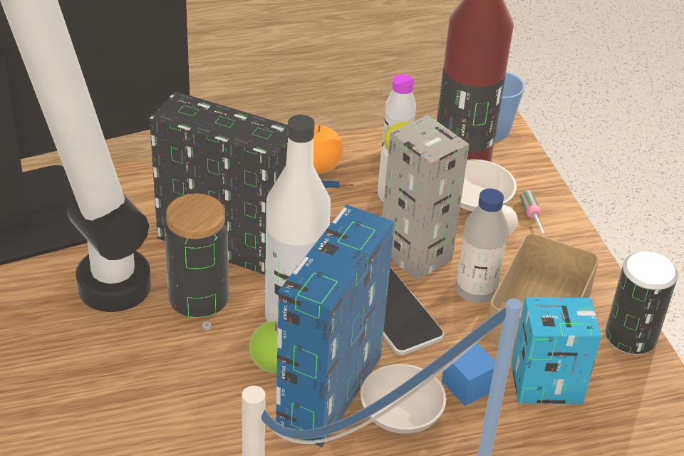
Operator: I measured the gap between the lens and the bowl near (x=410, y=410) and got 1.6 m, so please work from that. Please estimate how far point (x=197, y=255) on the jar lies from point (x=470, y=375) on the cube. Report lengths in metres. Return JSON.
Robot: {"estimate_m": 0.39}
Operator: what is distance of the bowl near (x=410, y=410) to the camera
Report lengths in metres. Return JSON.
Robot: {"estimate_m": 1.6}
